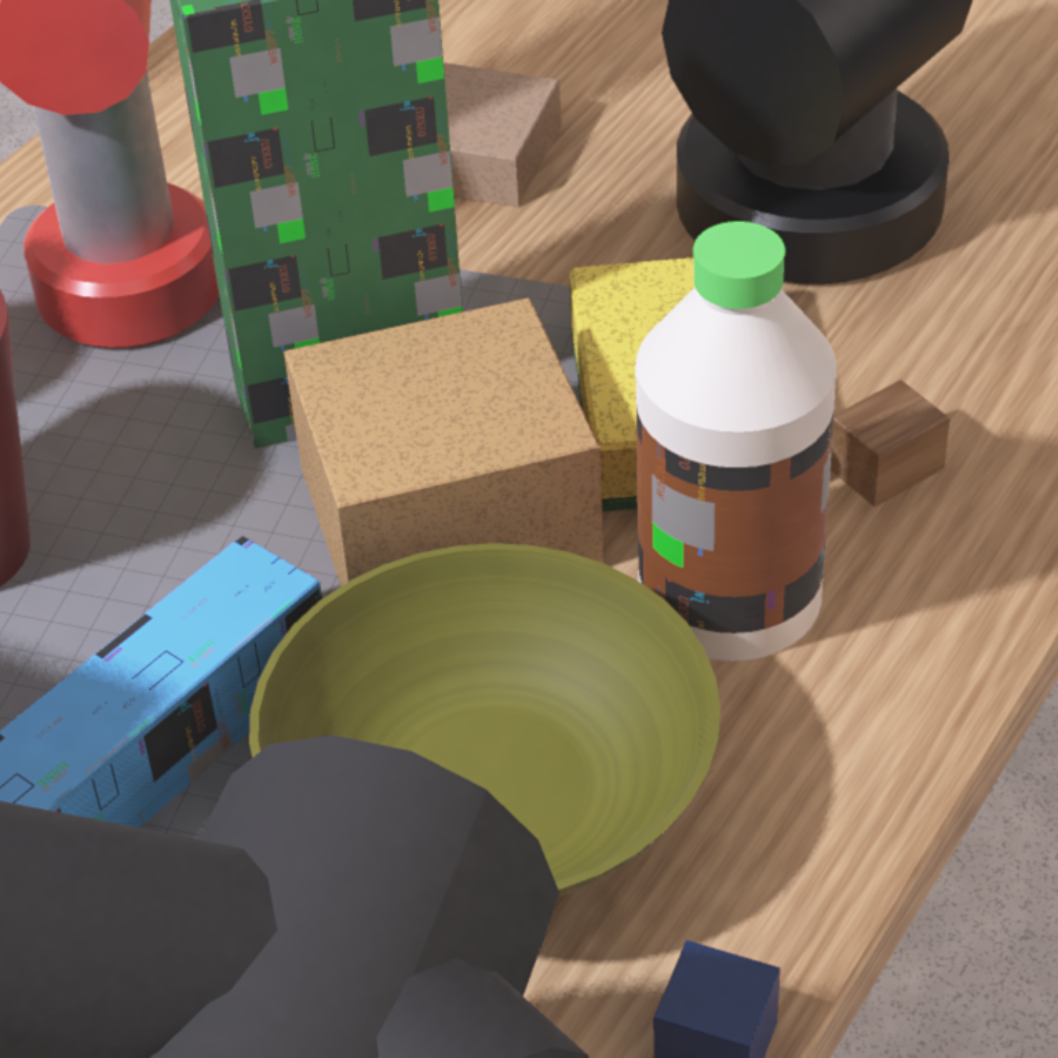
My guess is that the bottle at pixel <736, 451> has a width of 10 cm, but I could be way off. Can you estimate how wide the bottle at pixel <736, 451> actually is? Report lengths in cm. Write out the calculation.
Distance from the camera ≈ 83.3 cm
Endpoints: (637, 441), (831, 441)
Size in pixels = 831 - 637 = 194 px
Focal length ≈ 2400 px
Actual size = distance from the camera · size in pixels / focal length = 83.3 · 194 / 2400 = 6.7 cm
